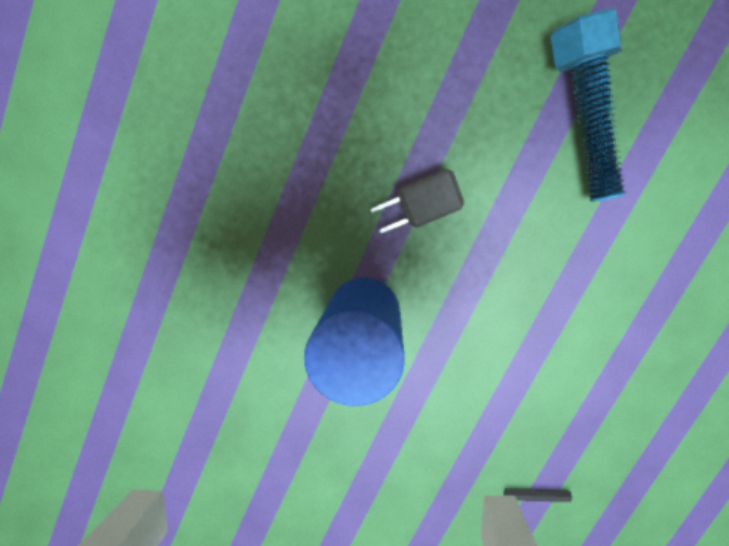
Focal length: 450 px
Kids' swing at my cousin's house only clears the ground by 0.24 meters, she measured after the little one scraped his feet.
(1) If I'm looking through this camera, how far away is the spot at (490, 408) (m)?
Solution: 0.29 meters or so.
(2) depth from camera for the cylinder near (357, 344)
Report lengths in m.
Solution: It's roughly 0.198 meters from the lens.
